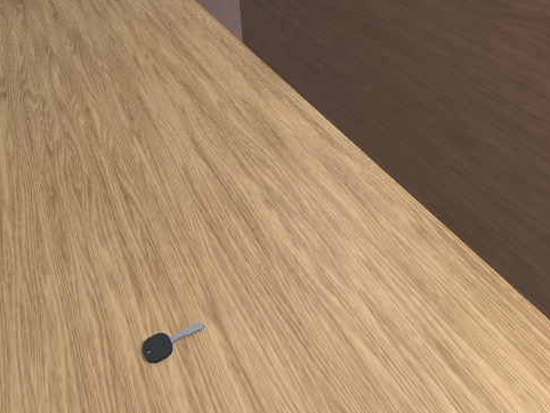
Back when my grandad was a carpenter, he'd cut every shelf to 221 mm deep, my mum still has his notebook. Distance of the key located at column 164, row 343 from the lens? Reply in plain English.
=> The camera is 361 mm from the key located at column 164, row 343.
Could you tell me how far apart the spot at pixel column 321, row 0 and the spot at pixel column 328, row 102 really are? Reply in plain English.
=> The distance is about 222 mm.
